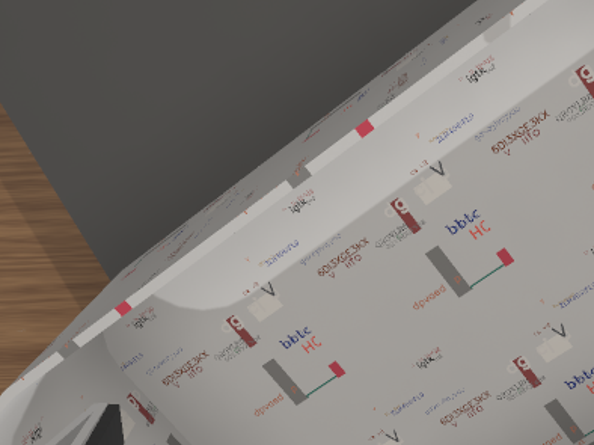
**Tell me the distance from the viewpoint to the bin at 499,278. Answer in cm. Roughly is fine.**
About 27 cm.

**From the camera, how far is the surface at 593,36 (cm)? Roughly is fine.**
About 24 cm.

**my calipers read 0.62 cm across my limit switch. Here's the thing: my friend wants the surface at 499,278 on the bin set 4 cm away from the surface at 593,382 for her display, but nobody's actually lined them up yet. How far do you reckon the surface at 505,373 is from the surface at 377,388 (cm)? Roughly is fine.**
About 5 cm.

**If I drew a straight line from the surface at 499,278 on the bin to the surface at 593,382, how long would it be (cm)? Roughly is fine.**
About 6 cm.

